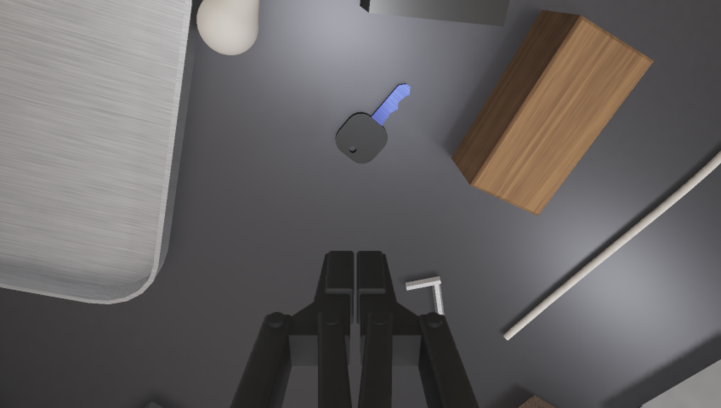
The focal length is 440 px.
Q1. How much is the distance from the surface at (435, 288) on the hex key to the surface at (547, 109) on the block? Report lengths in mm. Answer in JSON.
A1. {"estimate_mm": 135}

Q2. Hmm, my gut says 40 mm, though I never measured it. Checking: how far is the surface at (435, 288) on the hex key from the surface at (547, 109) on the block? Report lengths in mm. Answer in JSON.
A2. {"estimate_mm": 135}

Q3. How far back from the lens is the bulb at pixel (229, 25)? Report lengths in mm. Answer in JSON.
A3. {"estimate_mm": 184}

